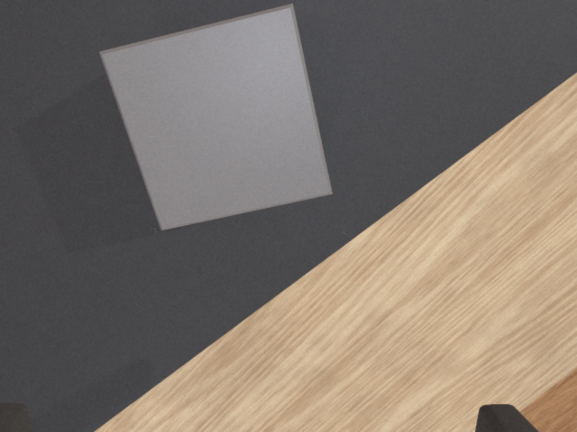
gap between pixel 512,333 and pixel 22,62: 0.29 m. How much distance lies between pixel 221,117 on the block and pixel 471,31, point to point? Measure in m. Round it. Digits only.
0.13
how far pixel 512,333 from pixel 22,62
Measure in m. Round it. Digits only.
0.29
